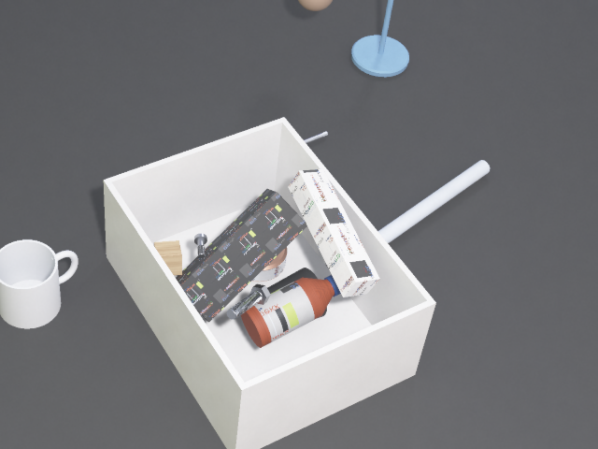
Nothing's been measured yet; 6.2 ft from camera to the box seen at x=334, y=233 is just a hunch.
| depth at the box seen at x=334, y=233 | 5.4 ft |
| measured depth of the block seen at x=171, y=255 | 5.6 ft |
